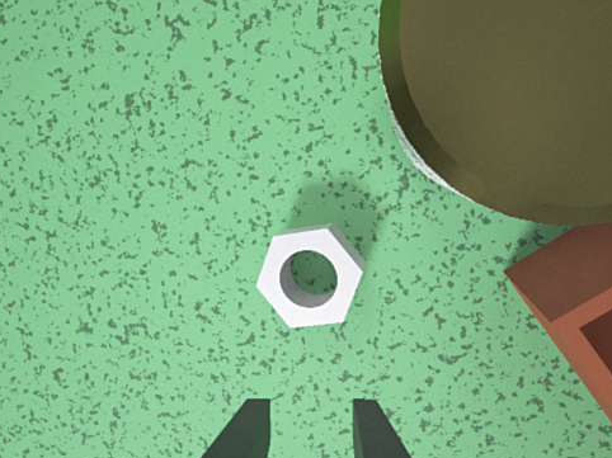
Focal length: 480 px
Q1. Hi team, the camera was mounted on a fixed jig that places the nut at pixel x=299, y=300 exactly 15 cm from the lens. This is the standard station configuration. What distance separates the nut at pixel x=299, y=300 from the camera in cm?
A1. 15 centimetres

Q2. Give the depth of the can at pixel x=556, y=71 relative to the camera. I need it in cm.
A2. approximately 6.3 centimetres

